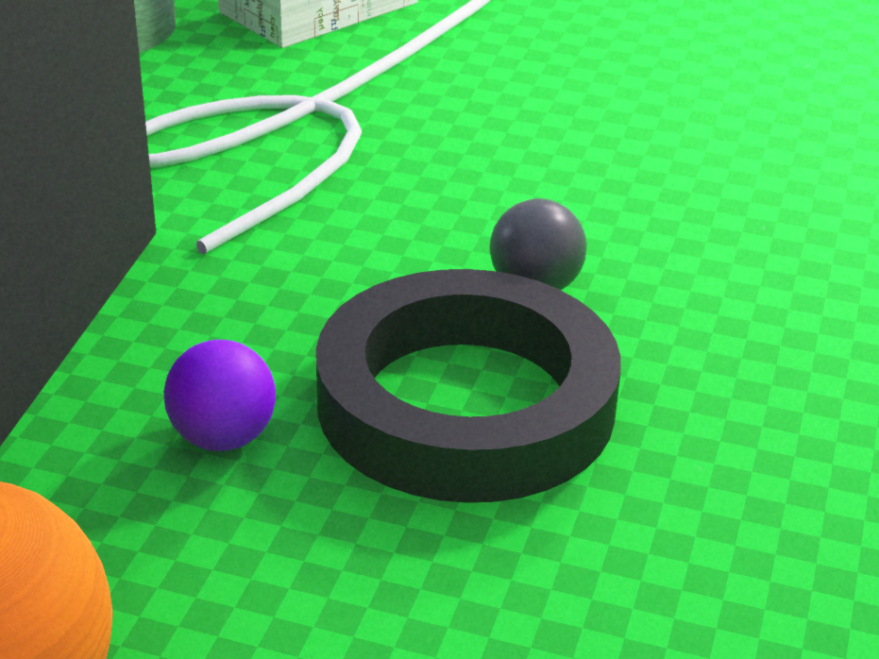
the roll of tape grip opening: 108 mm
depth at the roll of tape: 533 mm
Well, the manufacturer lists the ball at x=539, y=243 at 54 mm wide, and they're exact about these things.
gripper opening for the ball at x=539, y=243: 54 mm
